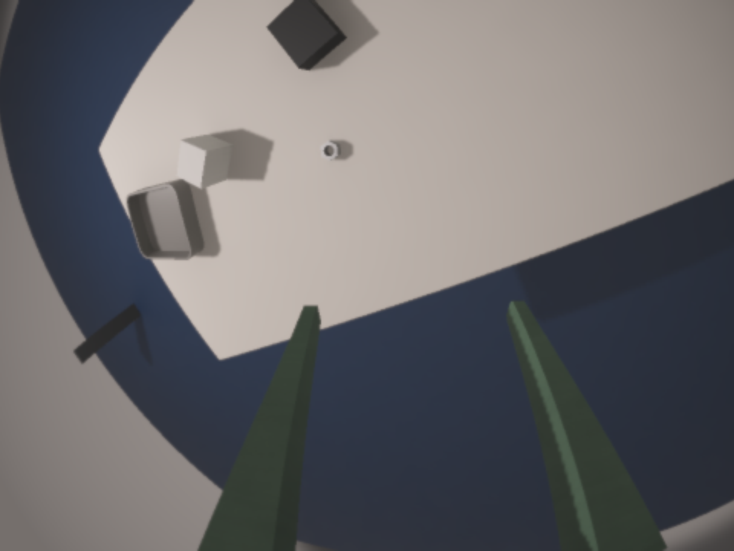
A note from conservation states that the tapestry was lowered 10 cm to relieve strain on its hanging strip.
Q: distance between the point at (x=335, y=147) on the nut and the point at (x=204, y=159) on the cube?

16.1 cm

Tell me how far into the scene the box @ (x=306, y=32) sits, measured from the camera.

25.7 cm

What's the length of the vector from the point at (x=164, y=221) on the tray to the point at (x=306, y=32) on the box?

38.4 cm

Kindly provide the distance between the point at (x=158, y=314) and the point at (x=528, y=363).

238.4 cm

